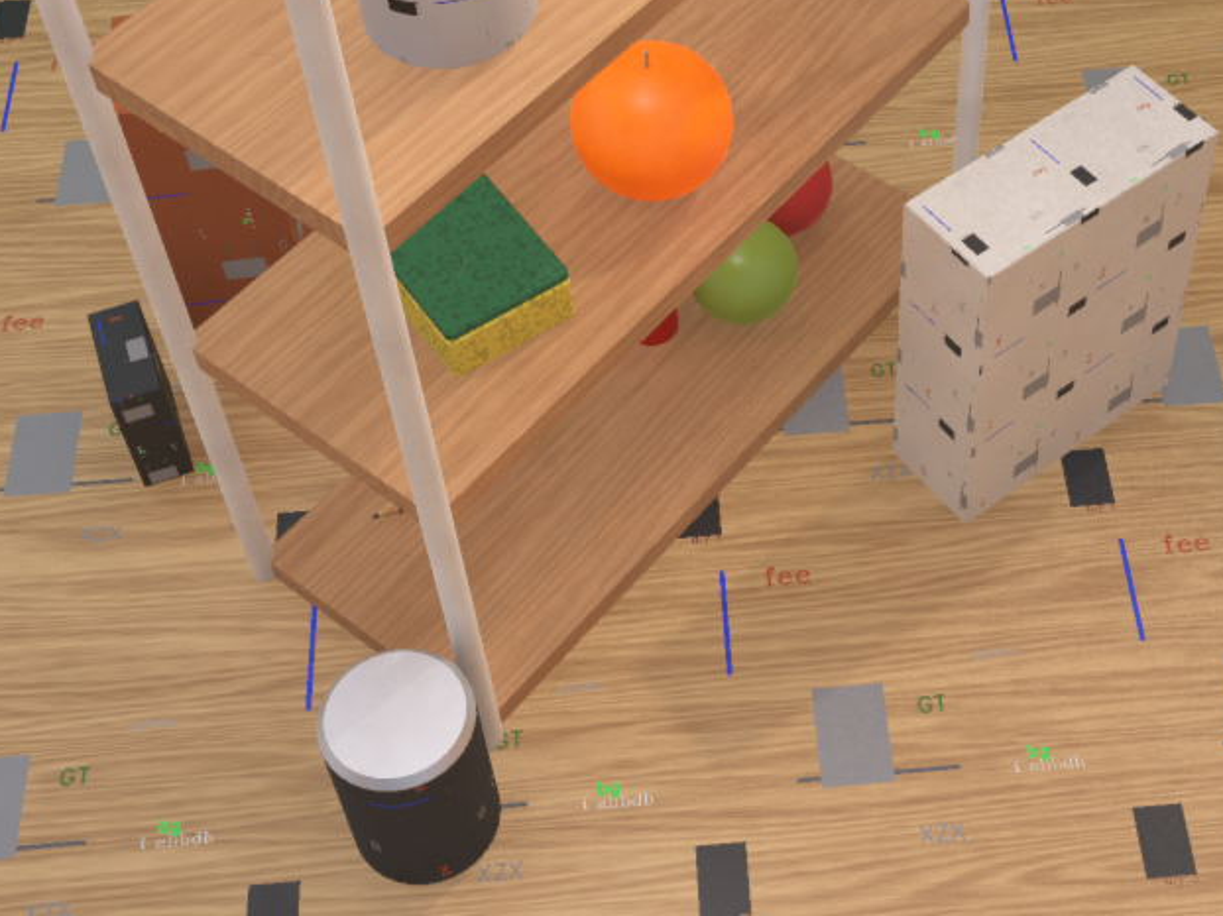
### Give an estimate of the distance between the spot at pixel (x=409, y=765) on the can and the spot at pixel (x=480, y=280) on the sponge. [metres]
0.225 metres

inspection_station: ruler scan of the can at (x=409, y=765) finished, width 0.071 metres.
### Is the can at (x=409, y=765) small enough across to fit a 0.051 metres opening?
no

